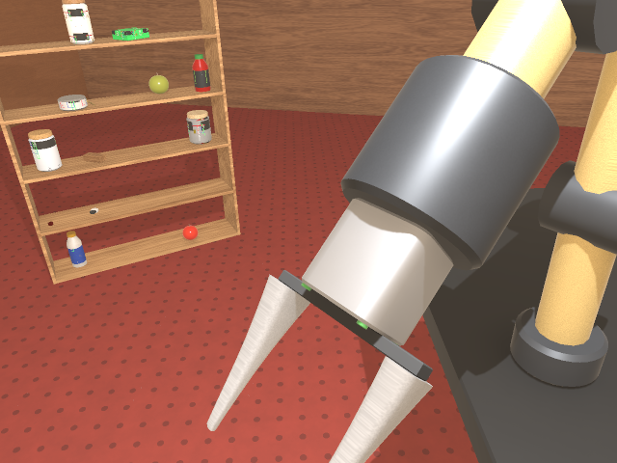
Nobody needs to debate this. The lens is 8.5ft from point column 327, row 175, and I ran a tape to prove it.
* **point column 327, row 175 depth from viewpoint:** 8.5ft.
